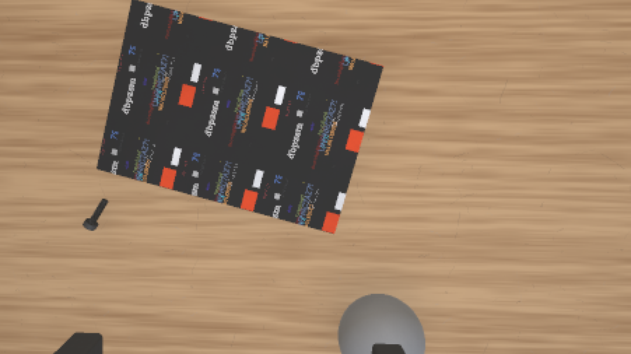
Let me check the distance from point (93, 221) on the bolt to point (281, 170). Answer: 16.8cm
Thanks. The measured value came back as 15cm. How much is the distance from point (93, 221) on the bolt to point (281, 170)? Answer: 15cm
